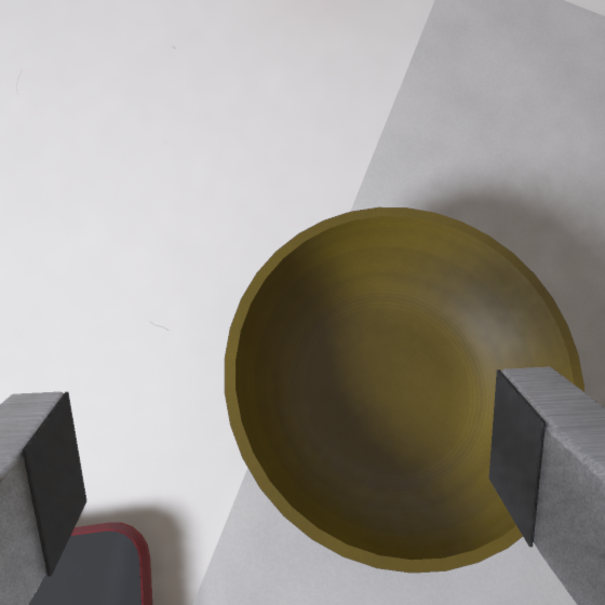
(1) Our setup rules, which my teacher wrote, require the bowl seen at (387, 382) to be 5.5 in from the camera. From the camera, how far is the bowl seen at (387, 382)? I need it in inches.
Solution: 7.2 in
